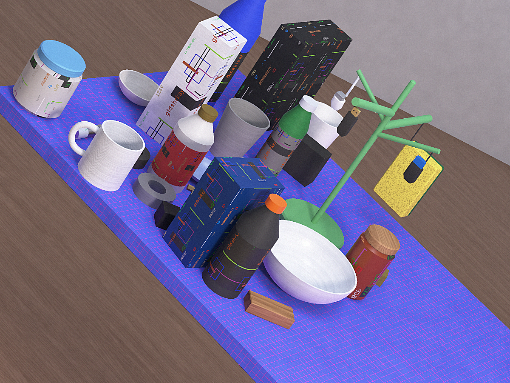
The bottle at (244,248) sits 2.4 meters from the camera.
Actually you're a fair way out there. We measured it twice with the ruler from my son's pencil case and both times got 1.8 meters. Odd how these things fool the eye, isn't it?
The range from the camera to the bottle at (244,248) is 1.8 meters.
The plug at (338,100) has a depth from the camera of 2 meters.
